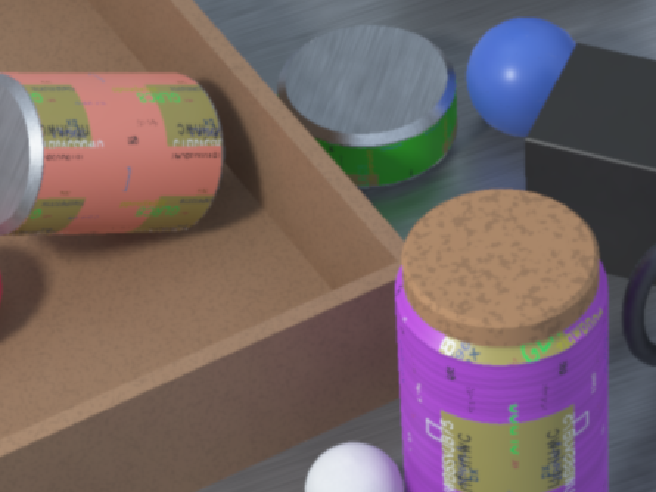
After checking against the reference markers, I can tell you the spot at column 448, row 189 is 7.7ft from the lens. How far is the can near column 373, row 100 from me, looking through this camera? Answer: 7.7ft
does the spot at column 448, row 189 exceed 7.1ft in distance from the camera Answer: yes
